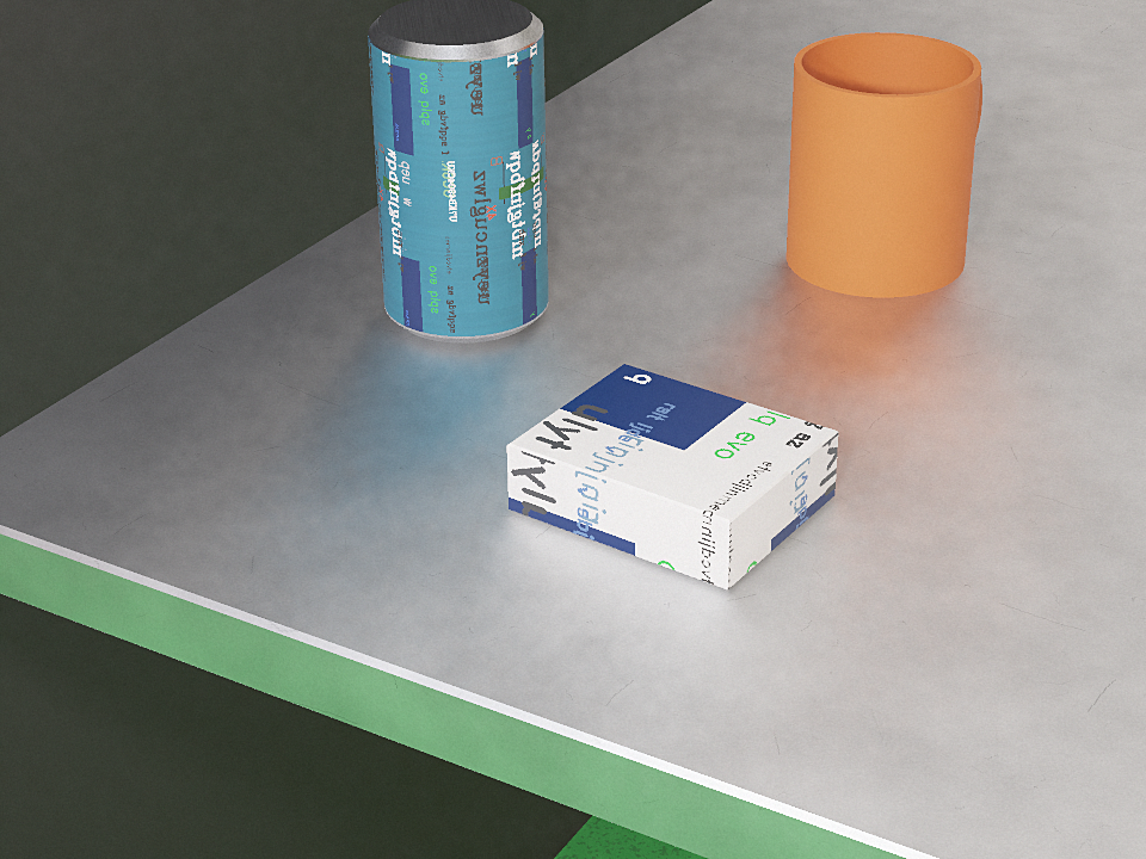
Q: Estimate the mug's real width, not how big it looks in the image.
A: 7.2 cm
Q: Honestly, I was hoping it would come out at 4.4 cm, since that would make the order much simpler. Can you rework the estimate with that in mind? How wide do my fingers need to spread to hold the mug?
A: 7.2 cm
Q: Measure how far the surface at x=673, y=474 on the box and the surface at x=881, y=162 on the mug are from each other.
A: 20.6 cm
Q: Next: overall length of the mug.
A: 11.3 cm
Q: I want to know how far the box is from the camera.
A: 71 cm
